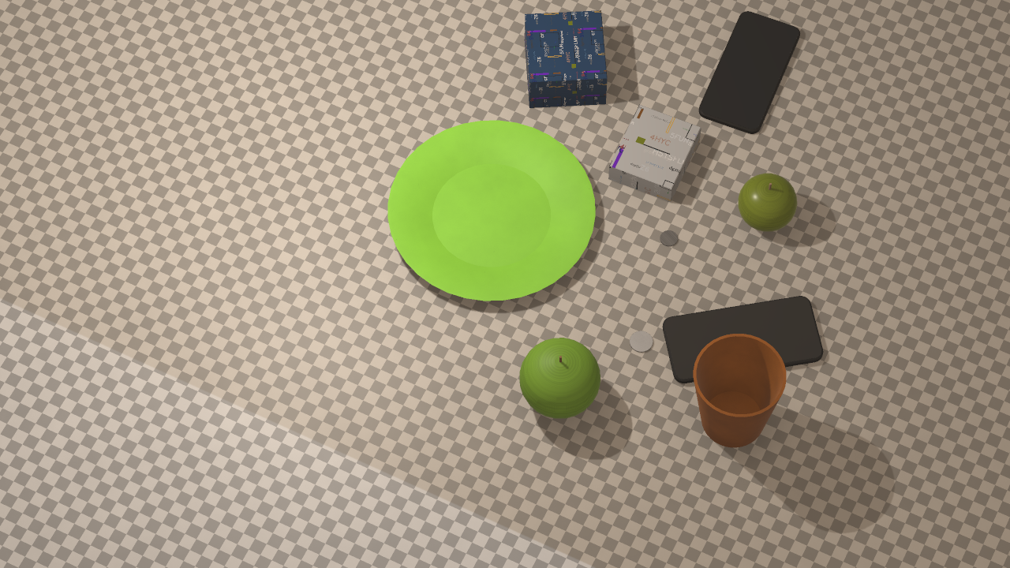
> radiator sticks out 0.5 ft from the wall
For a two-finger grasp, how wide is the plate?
0.7 ft
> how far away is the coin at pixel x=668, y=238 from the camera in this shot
9.7 ft
